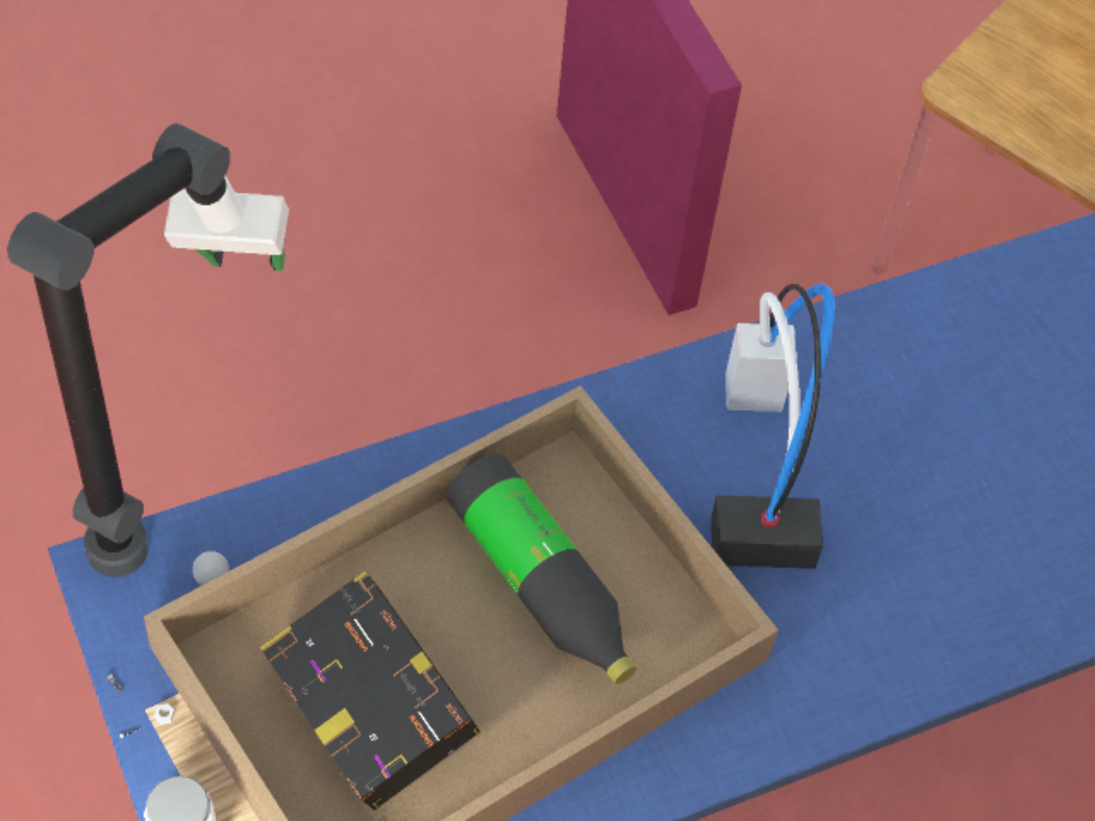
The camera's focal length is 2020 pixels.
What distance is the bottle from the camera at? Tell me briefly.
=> About 2.33 metres from the camera.
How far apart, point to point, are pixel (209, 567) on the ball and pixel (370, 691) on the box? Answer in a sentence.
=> My estimate is 0.26 metres.
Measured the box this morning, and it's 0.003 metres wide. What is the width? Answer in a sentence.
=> 0.003 metres can't be right. It looks like about 0.14 metres.
